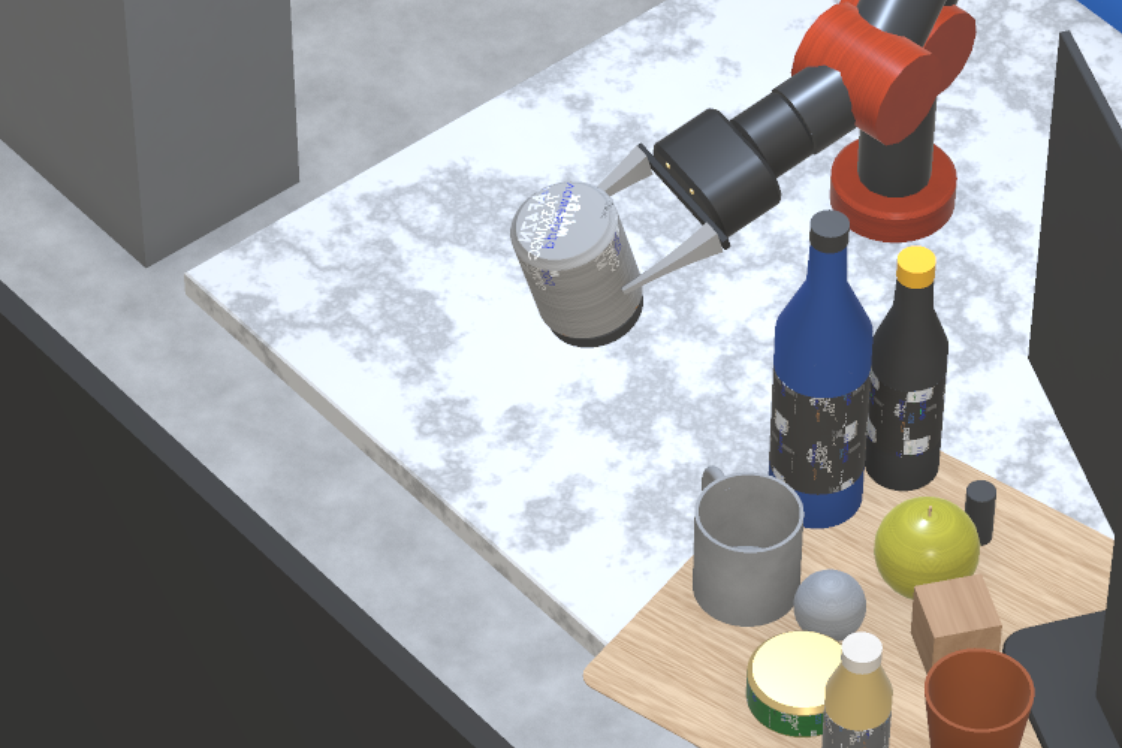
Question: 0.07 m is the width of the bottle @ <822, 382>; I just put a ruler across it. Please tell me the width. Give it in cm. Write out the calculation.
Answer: Real size = 7.0 cm (as stated)
No estimate is needed, so the answer is 7.0 cm.
